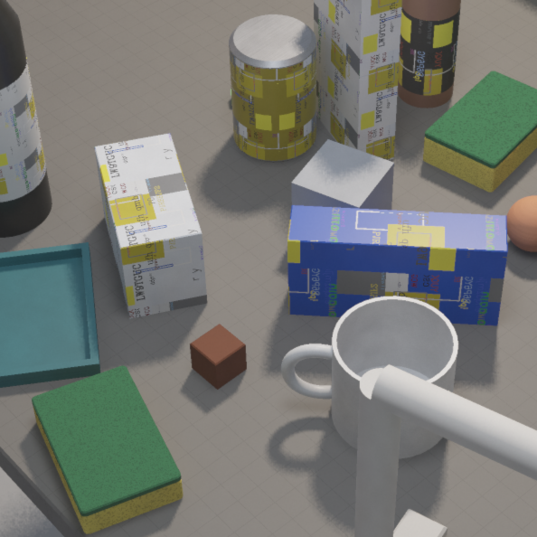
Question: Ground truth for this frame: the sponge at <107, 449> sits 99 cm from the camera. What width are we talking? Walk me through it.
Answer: Distance from the camera ≈ 99.0 cm (from the question)
Opposite edges: (56, 469), (155, 426)
Span in the image = √((155 − 56)² + (469 − 426)²) = 108 px
Focal length ≈ 1410 px
Real span = distance from the camera × span in the image ÷ focal length = 99.0 × 108 ÷ 1410 = 7.6 cm
